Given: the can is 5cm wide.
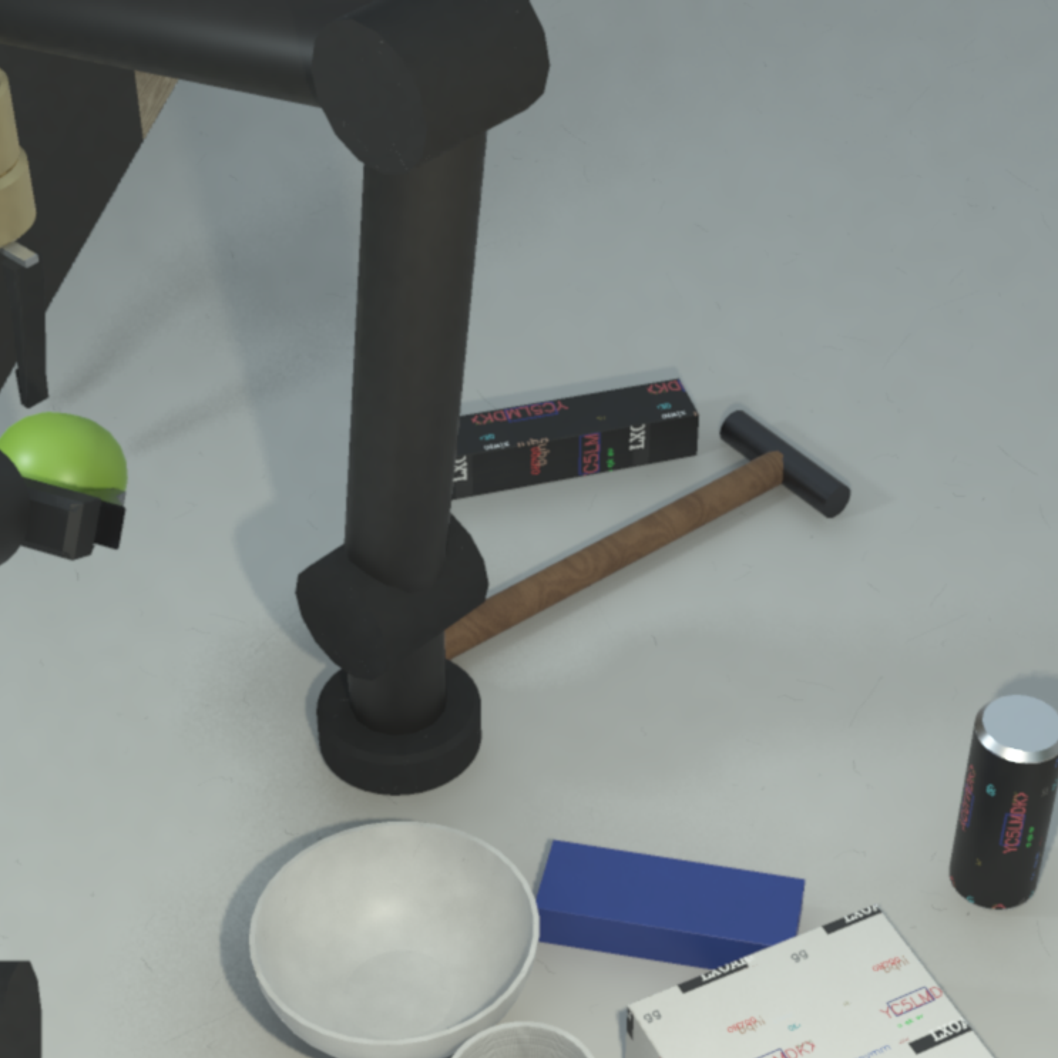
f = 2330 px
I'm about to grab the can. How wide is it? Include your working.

Physical size ≈ 5.0 cm (your figure)
There's nothing to calculate: the width is 5.0 cm.
